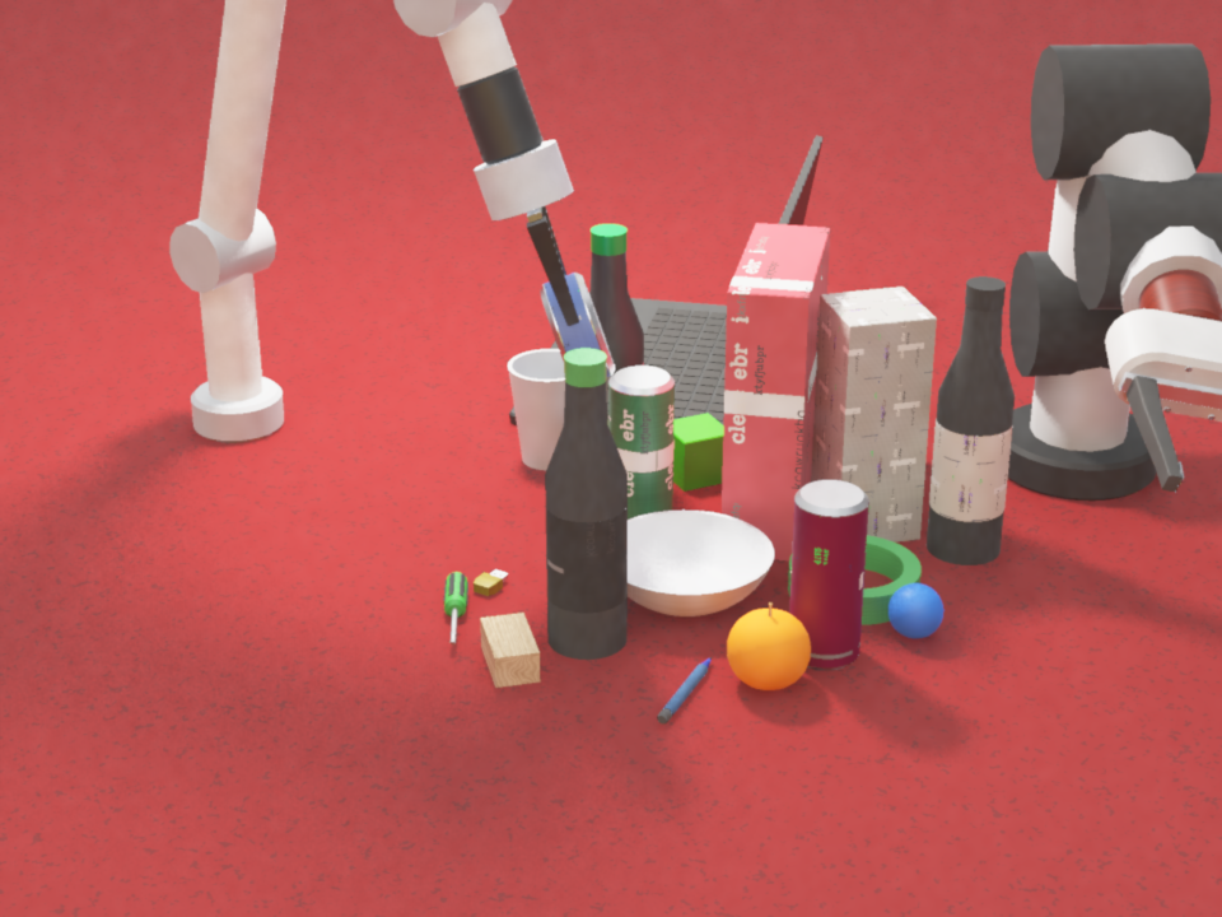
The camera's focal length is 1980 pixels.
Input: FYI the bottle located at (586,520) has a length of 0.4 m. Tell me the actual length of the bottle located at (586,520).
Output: 0.4 m
